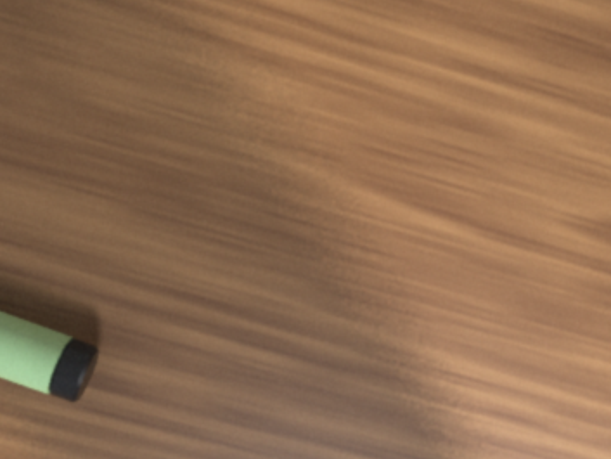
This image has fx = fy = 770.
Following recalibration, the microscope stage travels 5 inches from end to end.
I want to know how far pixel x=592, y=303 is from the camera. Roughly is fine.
around 9 inches
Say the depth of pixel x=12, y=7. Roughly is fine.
around 9 inches
